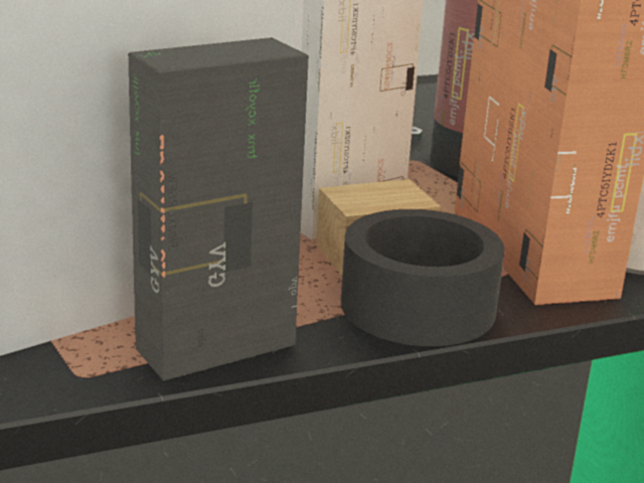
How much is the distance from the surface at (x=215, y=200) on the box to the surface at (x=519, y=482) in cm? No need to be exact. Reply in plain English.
The direct distance between the surface at (x=215, y=200) on the box and the surface at (x=519, y=482) works out to 124 cm.

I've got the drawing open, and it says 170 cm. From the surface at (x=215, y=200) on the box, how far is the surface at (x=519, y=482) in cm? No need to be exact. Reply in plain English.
The segment joining the surface at (x=215, y=200) on the box and the surface at (x=519, y=482) has a length of 170 cm.

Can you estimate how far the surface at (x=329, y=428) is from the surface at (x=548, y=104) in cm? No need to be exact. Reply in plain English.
A string stretched from the surface at (x=548, y=104) to the surface at (x=329, y=428) would measure 164 cm.

